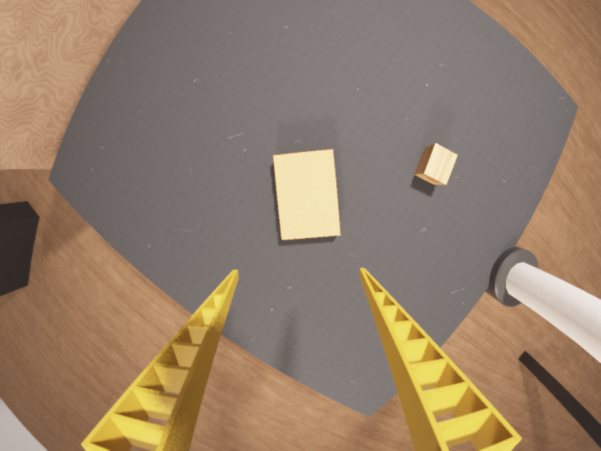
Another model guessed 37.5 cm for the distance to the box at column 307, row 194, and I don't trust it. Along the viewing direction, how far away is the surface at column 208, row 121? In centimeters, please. 35.7 cm.
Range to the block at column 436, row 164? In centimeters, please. 30.1 cm.
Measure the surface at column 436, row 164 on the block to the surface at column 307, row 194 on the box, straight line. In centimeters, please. 15.7 cm.
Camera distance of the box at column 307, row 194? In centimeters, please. 33 cm.
